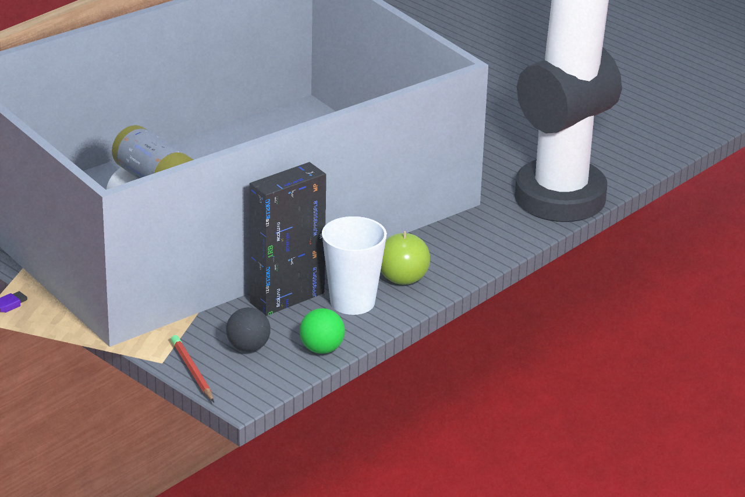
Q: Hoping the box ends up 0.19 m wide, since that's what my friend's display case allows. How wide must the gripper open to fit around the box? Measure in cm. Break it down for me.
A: Depth ≈ 281.1 cm
Opposite edges: (249, 238), (322, 238)
Apparent span = 322 - 249 = 73 px
Focal length ≈ 2210 px
Physical span = depth × apparent span / focal length = 281.1 × 73 / 2210 = 9.3 cm
